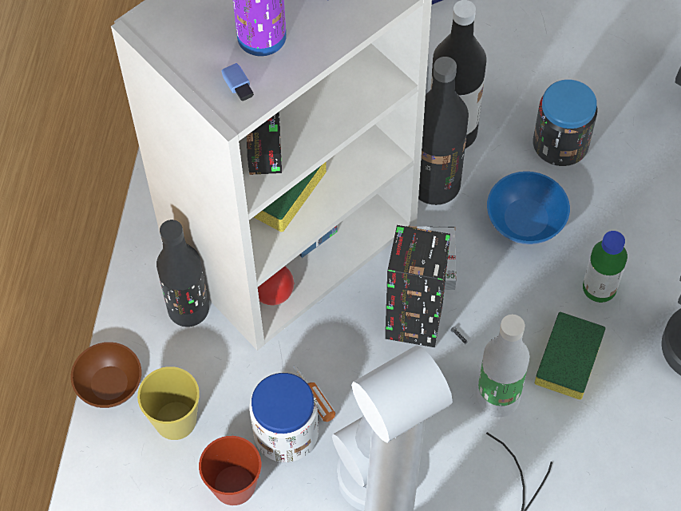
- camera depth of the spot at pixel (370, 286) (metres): 2.2
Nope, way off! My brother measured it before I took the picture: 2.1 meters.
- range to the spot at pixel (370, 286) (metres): 2.1
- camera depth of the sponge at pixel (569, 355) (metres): 2
